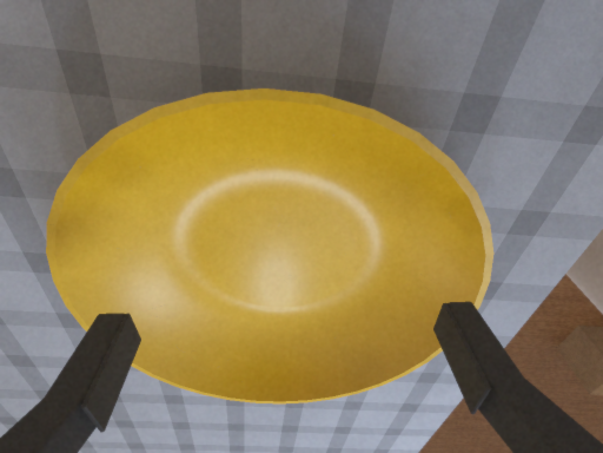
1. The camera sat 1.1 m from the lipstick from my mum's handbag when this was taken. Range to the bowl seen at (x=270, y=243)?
About 0.163 m
